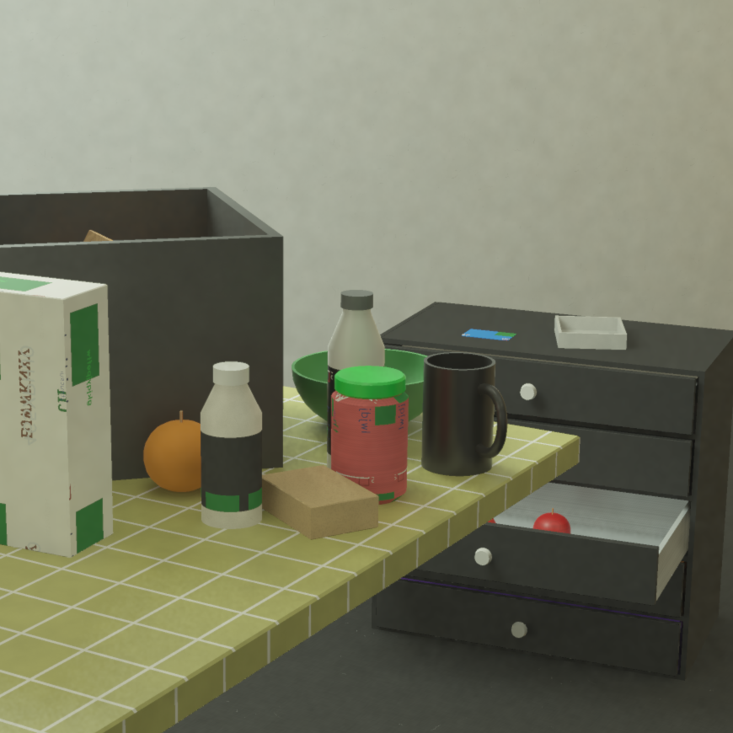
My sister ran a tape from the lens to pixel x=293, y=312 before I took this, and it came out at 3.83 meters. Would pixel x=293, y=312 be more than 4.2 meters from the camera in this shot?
no
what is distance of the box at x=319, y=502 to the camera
around 1.28 meters
